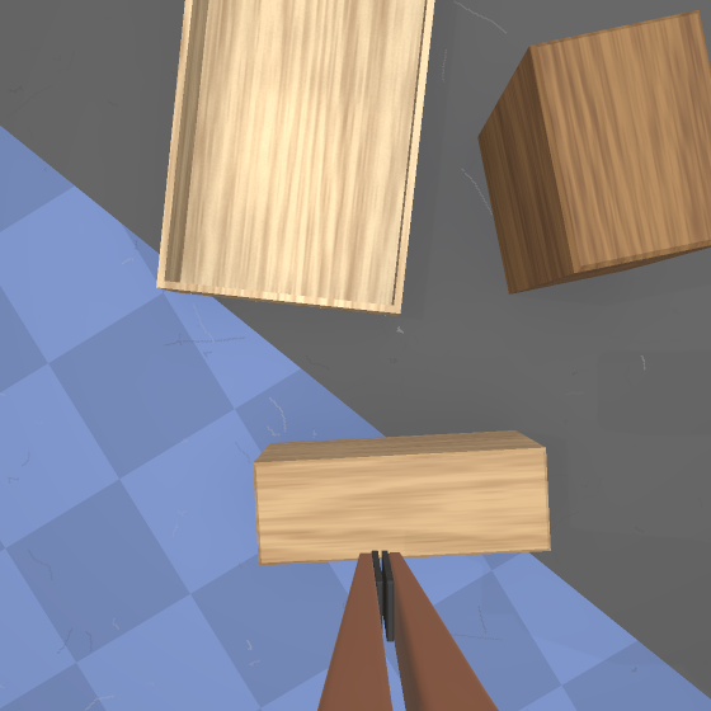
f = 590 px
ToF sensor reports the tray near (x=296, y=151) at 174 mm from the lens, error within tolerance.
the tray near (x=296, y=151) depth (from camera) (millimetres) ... 174
